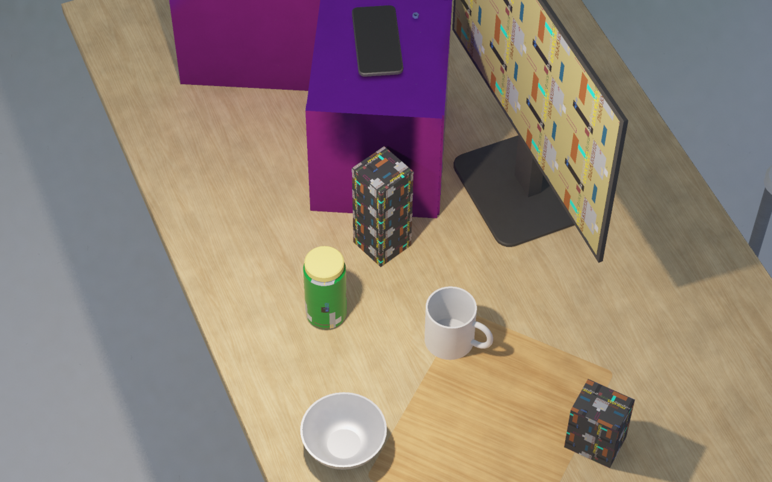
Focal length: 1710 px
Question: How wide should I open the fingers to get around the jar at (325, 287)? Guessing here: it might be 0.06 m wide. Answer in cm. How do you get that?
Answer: Distance from the camera: about 278.1 cm
Opposite edges: (304, 287), (345, 286)
Size in pixels = sqrt((345 - 304)^2 + (287 - 286)^2) = 41 px
Actual size = distance from the camera * size in pixels / focal length = 278.1 * 41 / 1710 = 6.7 cm
